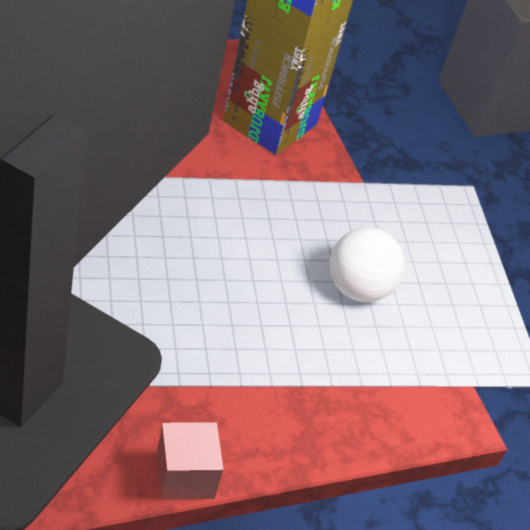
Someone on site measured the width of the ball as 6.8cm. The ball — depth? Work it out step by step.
Physical span ~ 6.8 cm, as given
Endpoints: (329, 265), (404, 265)
Span in the image = 404 - 329 = 75 px
Focal length ~ 1180 px
Depth = focal length * physical span / span in the image = 1180 * 6.8 / 75 = 107.0 cm
